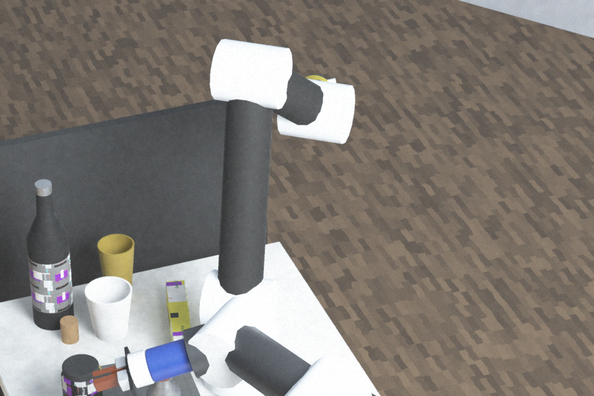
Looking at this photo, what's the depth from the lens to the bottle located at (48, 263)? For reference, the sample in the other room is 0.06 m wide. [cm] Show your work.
Actual size ≈ 7.5 cm
Edge pixels: (27, 256), (69, 253)
Size in pixels = √((69 - 27)² + (256 - 253)²) = 42 px
Focal length ≈ 2110 px
Depth = focal length × actual size / size in pixels = 2110 × 7.5 / 42 = 376.8 cm
